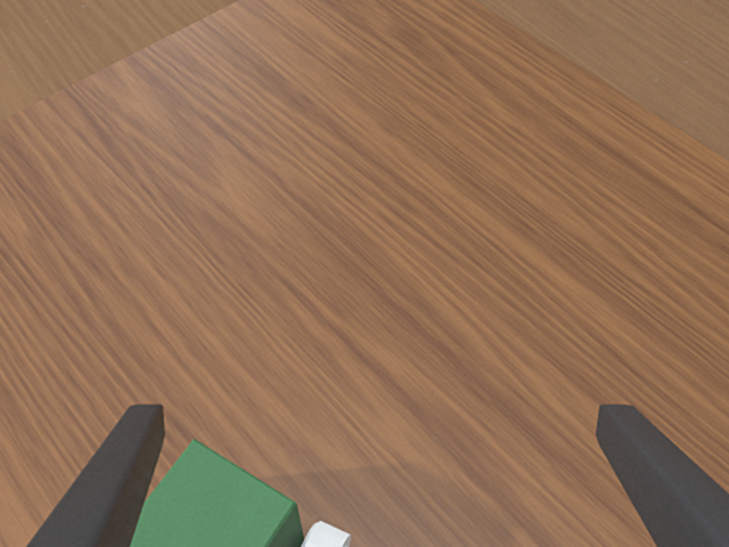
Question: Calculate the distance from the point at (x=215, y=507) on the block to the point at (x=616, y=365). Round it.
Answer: My estimate is 0.13 meters.

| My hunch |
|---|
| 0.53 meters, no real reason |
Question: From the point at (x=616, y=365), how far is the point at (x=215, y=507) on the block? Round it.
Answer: Close to 0.13 meters.

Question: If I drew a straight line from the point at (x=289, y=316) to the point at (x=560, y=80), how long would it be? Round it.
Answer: About 0.15 meters apart.

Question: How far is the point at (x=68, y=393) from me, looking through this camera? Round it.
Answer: The camera is 0.24 meters from the point at (x=68, y=393).

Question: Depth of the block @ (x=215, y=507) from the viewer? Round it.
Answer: Roughly 0.18 meters.

